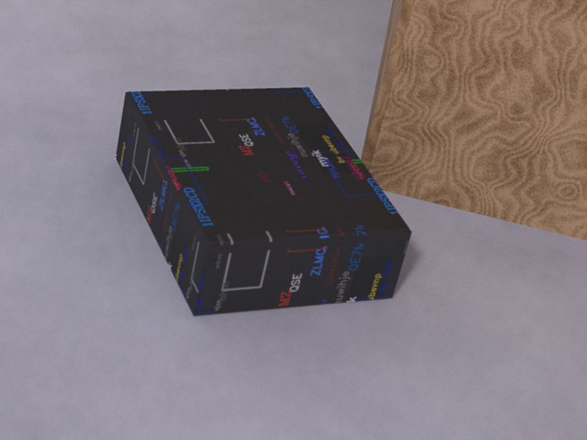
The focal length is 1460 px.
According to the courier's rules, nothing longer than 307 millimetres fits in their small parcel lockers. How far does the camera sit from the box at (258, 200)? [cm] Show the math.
Actual span ≈ 8.2 cm
Edges: (139, 205), (378, 184)
Apparent span = √((378 − 139)² + (205 − 184)²) = 240 px
Distance = focal length × actual span / apparent span = 1460 × 8.2 / 240 = 49.9 cm
